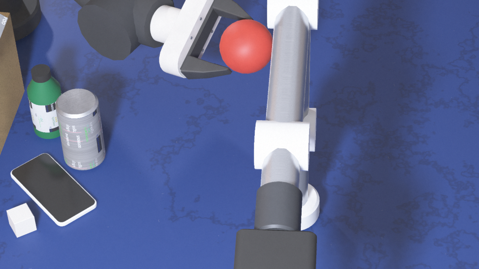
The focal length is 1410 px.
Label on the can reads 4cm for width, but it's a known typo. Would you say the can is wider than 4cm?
yes

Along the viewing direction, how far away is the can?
215cm

